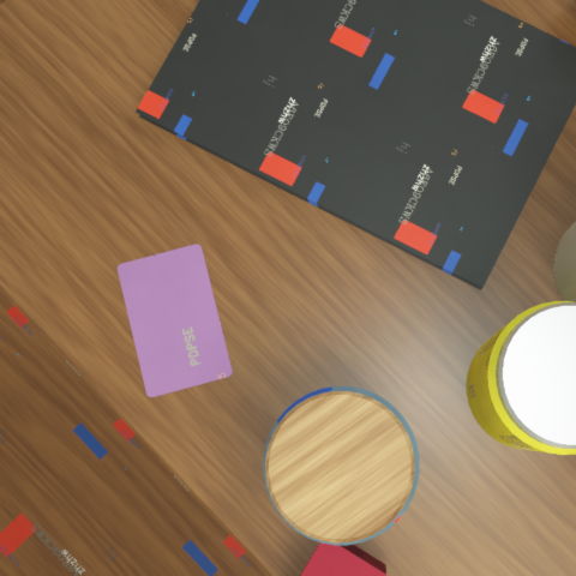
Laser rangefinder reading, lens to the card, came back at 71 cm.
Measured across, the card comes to 6.3 cm.
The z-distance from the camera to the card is 71 cm.
